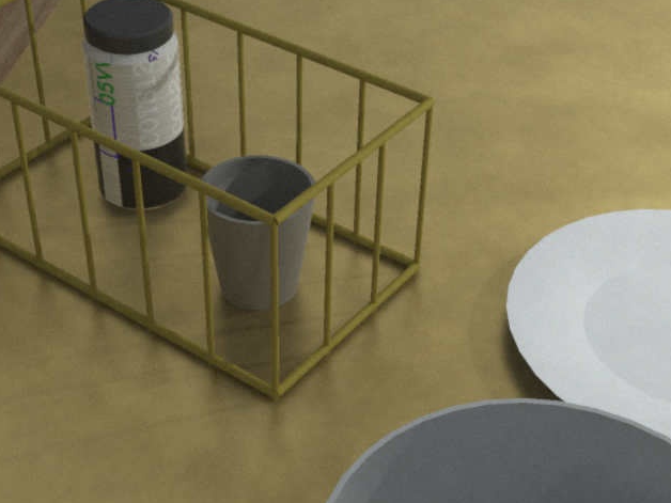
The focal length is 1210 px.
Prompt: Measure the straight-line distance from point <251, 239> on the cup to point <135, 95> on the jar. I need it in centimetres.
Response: 14.3

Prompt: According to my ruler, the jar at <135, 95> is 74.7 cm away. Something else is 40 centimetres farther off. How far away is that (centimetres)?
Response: 114.7

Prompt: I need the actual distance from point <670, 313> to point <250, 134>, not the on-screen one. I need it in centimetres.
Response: 32.8

